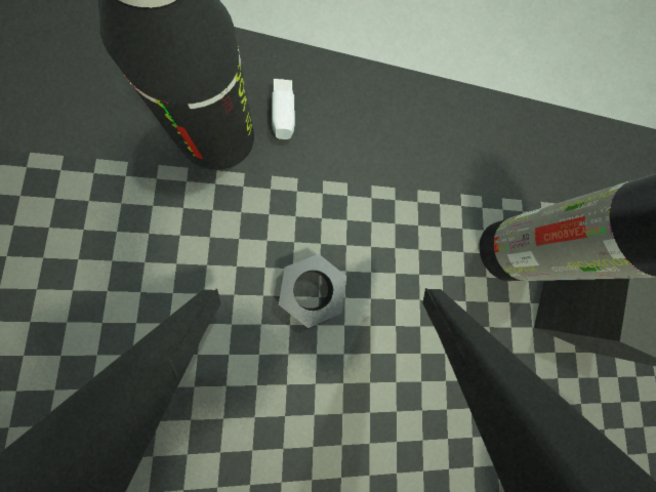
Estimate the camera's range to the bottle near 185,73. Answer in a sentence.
The distance between the lens and the bottle near 185,73 is 105mm.
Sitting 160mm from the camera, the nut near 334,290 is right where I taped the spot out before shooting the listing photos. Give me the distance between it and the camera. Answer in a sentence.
The distance from the camera to the nut near 334,290 is 160mm.
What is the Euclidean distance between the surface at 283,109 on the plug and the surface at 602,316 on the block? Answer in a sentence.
In the real scene, the surface at 283,109 on the plug and the surface at 602,316 on the block are separated by 235mm, point to point.
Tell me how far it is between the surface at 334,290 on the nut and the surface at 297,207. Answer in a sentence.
From the surface at 334,290 on the nut to the surface at 297,207 it is 64mm.
